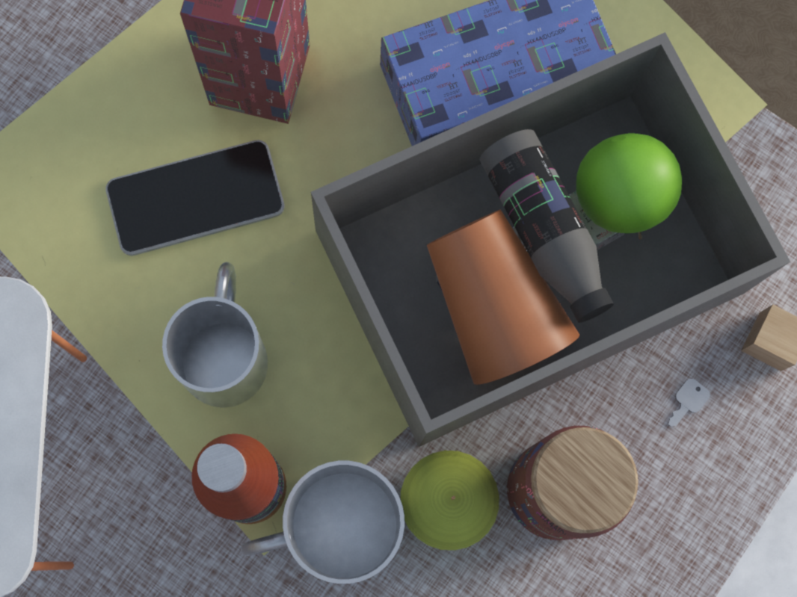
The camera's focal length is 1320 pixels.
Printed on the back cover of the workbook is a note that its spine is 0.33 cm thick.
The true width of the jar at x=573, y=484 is 8 cm.
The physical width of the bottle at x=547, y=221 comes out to 5 cm.
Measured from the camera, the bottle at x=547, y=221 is 99 cm away.
